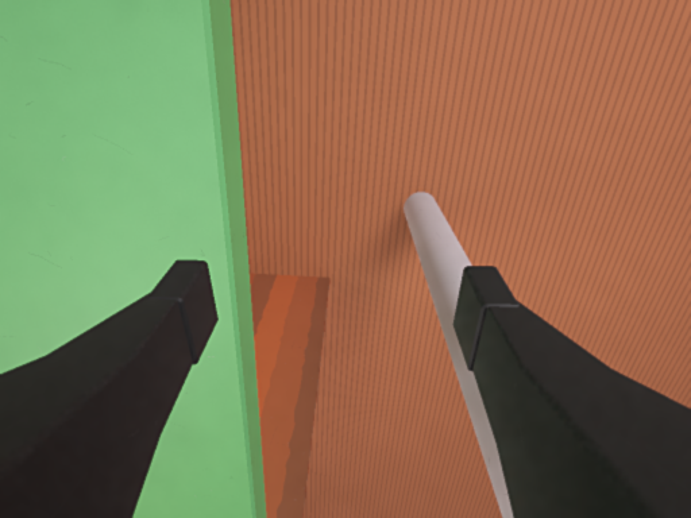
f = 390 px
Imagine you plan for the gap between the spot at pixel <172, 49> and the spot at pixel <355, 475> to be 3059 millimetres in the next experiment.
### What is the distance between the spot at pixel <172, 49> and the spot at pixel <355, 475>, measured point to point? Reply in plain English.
Roughly 1784 millimetres.

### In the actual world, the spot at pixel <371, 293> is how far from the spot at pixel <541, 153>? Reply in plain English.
Somewhere around 610 millimetres.

